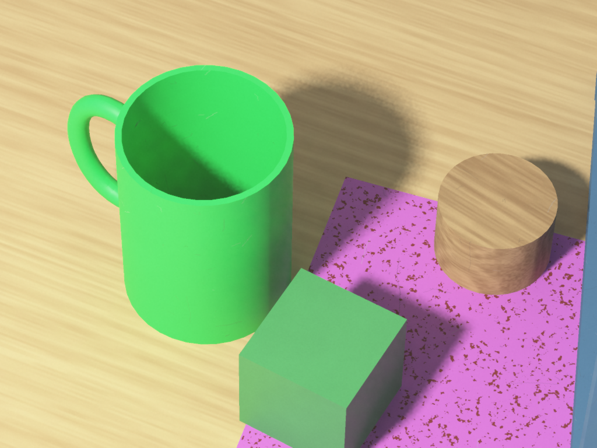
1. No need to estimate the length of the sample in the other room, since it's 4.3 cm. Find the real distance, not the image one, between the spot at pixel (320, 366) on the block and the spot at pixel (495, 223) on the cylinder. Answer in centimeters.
12 cm
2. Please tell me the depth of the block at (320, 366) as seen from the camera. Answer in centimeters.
114 cm
